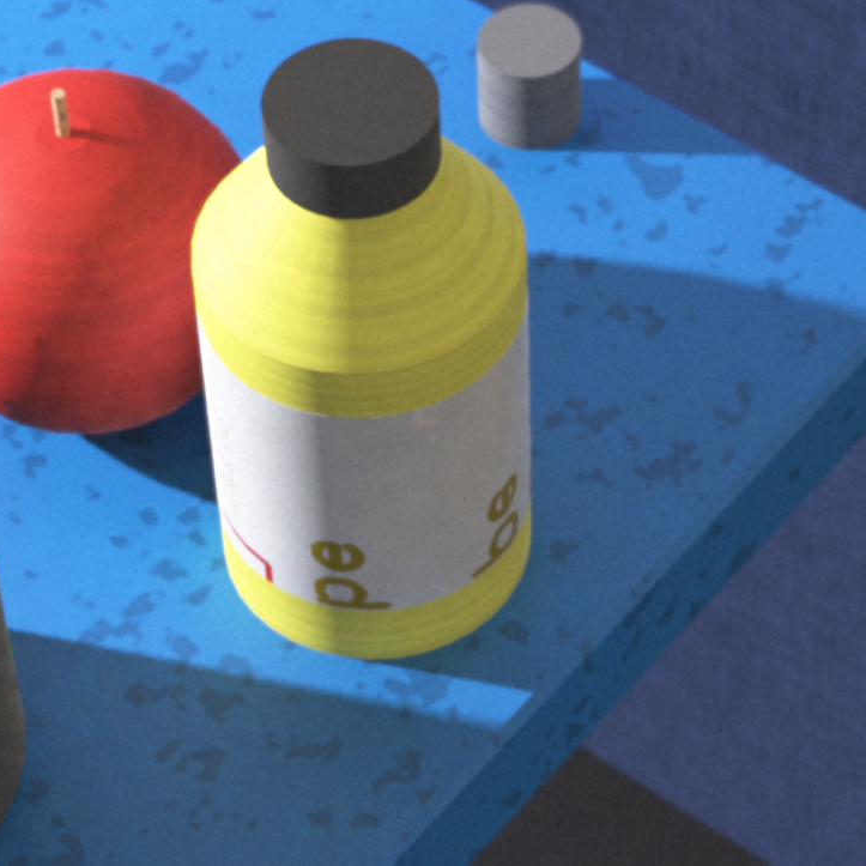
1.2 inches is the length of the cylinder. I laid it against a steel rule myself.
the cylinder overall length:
1.2 inches
